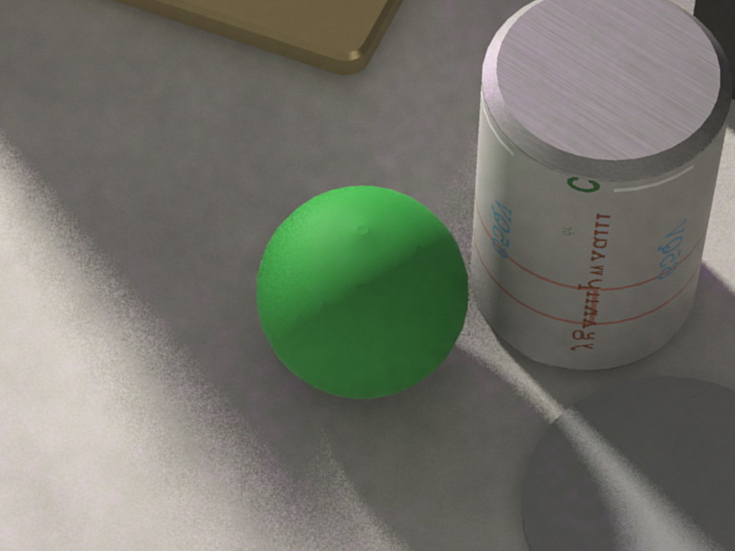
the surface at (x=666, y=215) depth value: 0.753 meters
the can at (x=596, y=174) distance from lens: 0.731 meters
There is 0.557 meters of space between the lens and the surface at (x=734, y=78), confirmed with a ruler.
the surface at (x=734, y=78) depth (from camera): 0.557 meters
